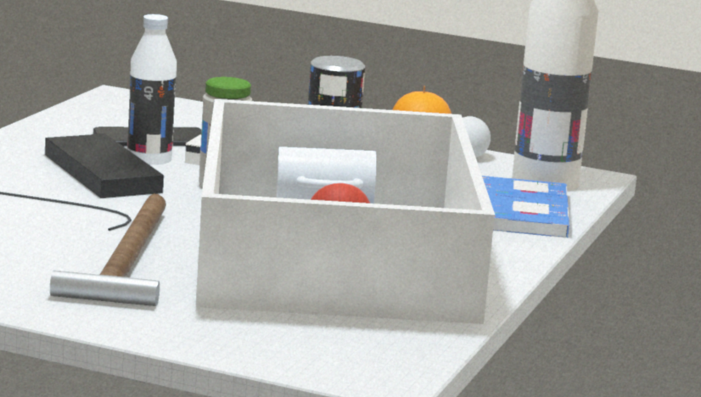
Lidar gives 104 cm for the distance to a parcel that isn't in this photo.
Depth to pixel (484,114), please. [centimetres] 598 cm
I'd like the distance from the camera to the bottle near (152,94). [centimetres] 247 cm
